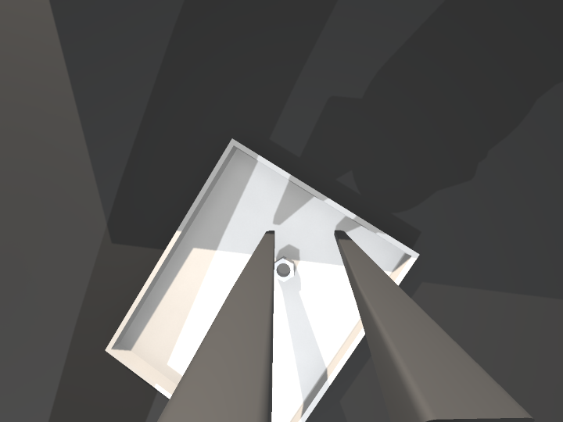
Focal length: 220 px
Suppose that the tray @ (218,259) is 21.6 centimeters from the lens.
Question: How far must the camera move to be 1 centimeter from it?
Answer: That would be 20.6 centimeters.

